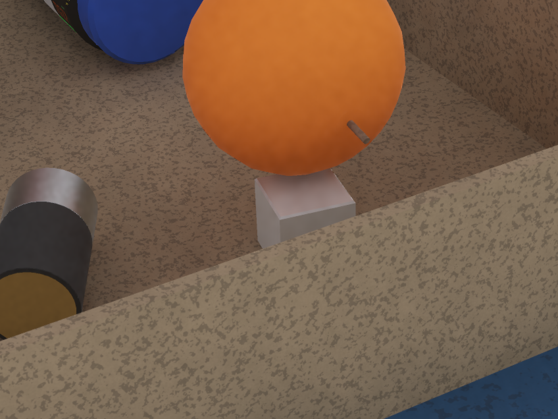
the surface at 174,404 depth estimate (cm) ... 42
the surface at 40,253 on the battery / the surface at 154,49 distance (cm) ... 18.7
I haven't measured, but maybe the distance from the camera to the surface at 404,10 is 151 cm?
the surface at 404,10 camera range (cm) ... 65.6
